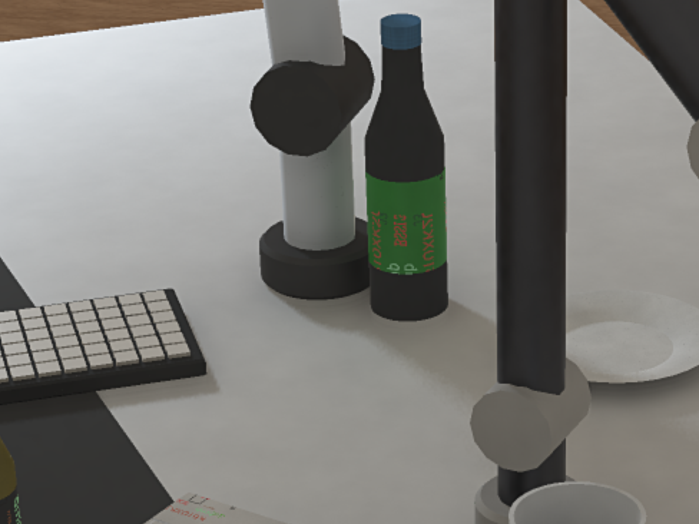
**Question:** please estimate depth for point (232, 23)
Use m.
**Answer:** 2.64 m

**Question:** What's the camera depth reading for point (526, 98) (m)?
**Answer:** 1.56 m

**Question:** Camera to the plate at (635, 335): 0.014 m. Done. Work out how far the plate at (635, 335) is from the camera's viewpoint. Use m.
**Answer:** I think there's been a mix-up: it looks like 1.97 m, not 0.014 m.

